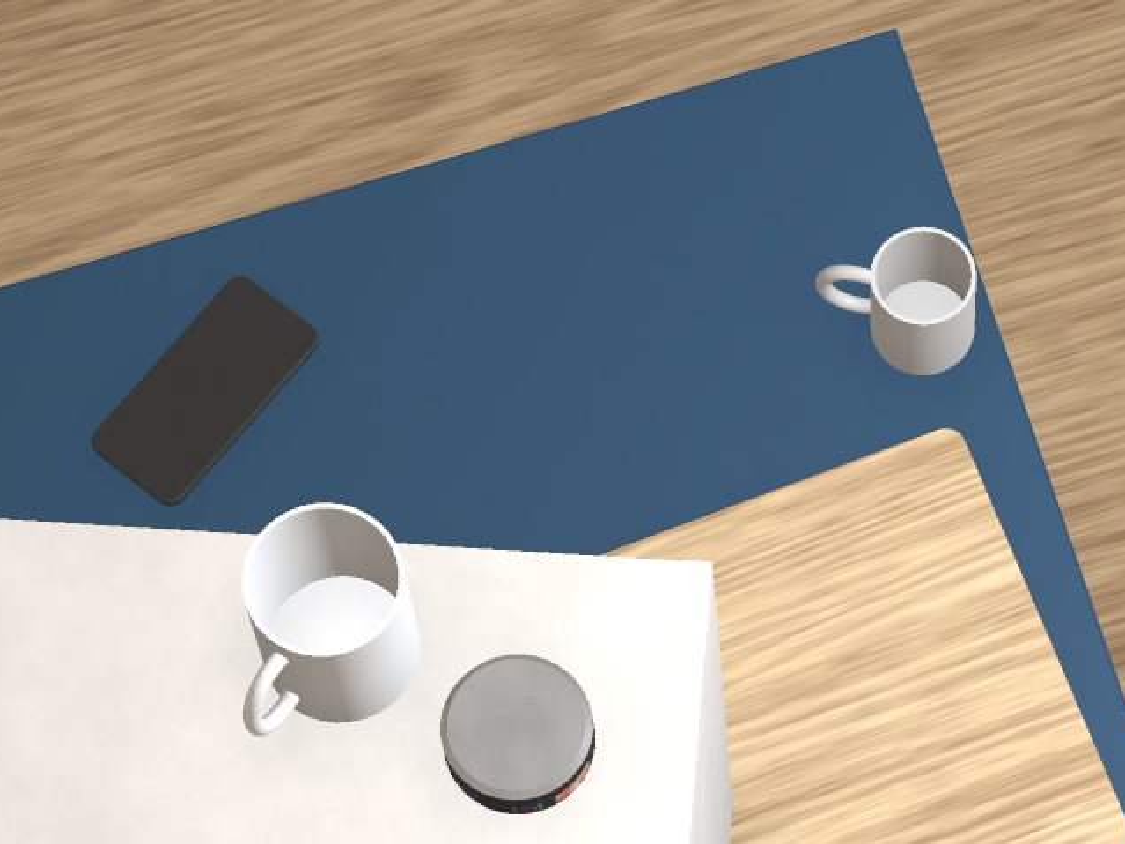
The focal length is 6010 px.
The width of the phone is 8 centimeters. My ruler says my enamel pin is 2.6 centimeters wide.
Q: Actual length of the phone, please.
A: Roughly 17 centimeters.
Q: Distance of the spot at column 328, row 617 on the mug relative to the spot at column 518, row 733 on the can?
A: Roughly 15 centimeters.
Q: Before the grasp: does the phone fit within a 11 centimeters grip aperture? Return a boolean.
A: True
